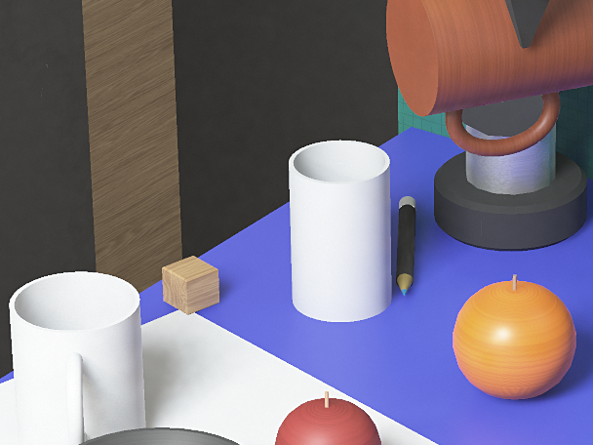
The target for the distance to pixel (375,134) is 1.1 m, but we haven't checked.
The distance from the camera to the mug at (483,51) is 2.1 m.
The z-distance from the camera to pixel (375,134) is 4 m.
